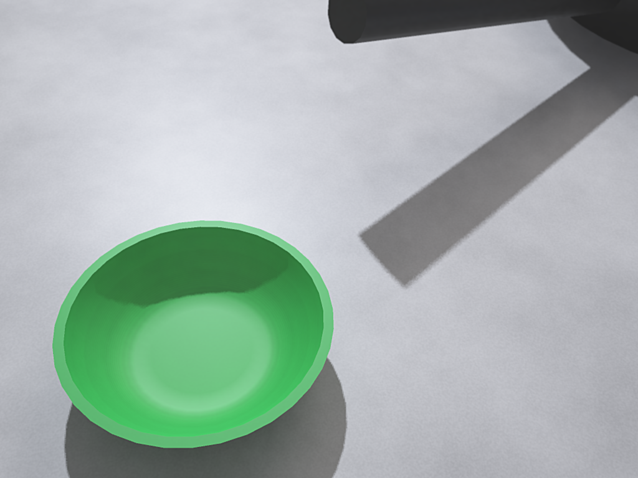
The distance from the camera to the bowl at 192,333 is 20.1 centimetres.
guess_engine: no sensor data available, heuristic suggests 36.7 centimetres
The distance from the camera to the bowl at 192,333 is 20.1 centimetres.
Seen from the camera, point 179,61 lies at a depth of 31.9 centimetres.
